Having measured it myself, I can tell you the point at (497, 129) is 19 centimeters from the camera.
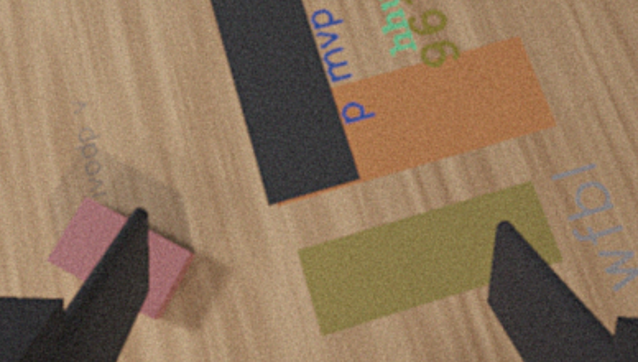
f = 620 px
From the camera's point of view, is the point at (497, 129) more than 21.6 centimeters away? no
